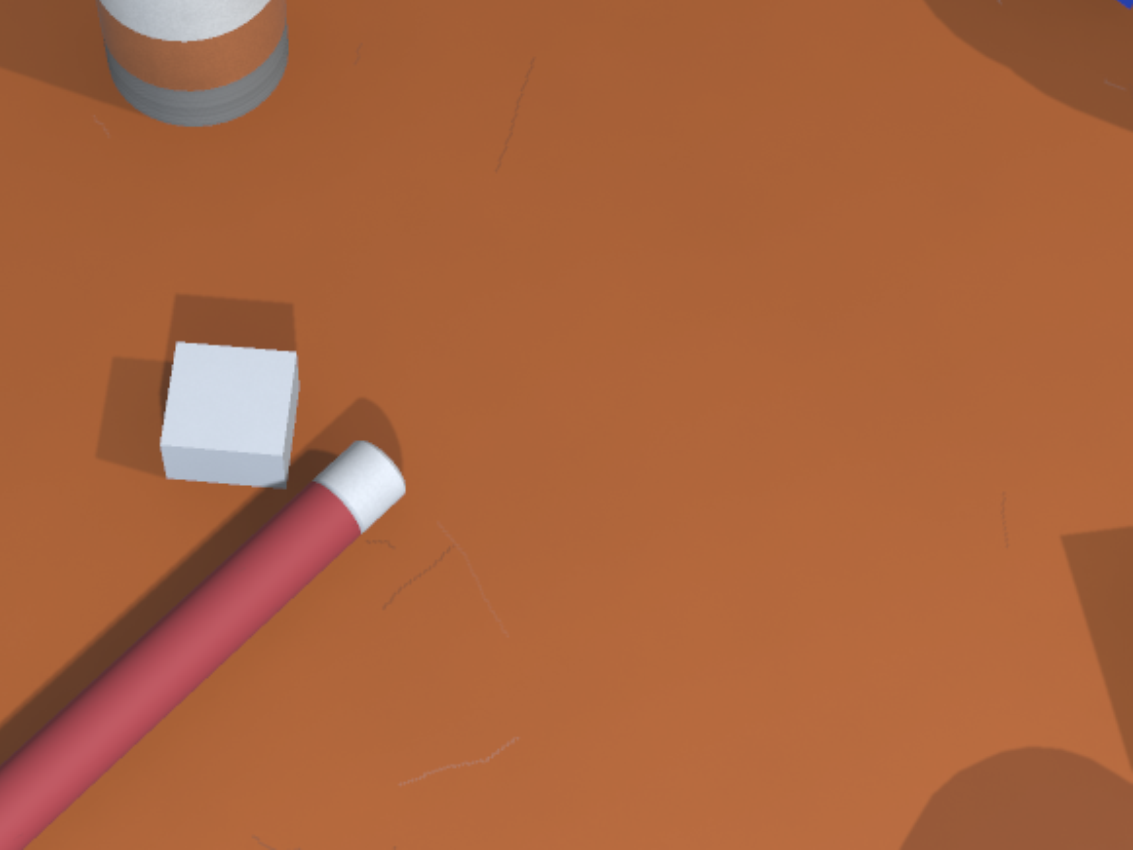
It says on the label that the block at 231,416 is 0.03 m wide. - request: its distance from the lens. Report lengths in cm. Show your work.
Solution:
True size = 3.0 cm, as given
Edges: (165, 409), (293, 420)
Size in the image = √((293 − 165)² + (420 − 409)²) = 128 px
Focal length ≈ 2370 px
Depth = focal length × true size ÷ size in the image = 2370 × 3.0 ÷ 128 = 55.5 cm
